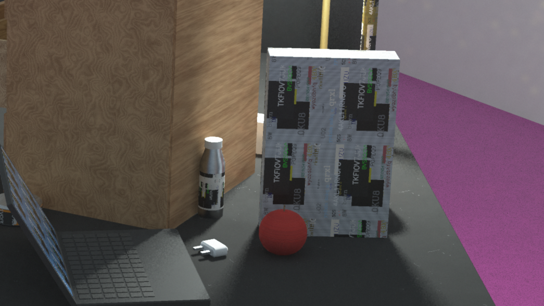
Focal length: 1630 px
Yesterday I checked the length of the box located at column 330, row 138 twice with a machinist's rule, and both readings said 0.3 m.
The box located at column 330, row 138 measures 0.2 m across.
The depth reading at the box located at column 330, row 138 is 2.5 m.
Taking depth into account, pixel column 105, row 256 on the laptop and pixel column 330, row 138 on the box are 0.4 m apart.
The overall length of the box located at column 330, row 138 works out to 0.3 m.
